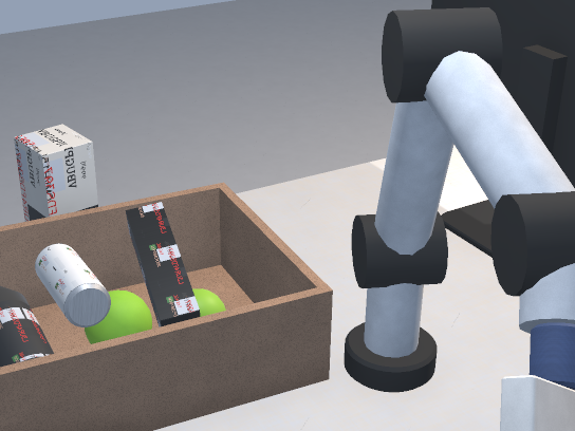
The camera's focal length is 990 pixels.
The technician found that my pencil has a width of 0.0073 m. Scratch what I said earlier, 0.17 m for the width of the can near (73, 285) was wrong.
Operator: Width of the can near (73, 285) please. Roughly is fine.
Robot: 0.05 m
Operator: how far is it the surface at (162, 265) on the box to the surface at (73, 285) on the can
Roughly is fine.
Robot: 0.11 m
